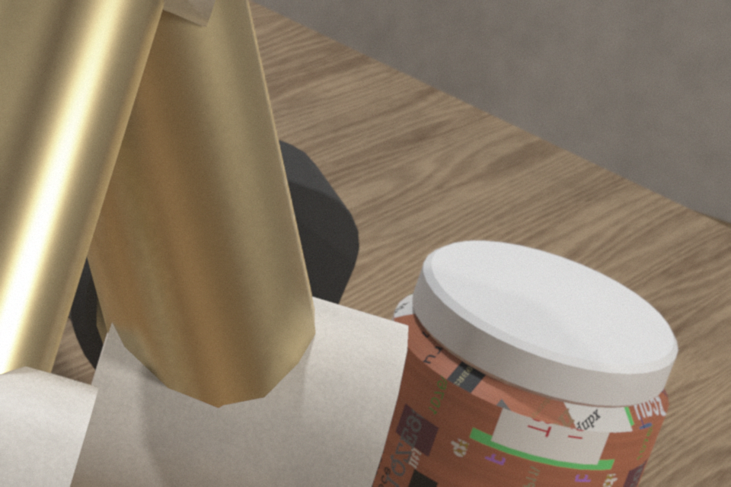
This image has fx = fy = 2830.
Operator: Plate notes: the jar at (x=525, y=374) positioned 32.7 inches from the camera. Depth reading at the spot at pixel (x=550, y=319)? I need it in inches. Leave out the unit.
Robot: 33.5
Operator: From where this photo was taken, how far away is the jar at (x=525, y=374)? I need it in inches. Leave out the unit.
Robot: 32.7
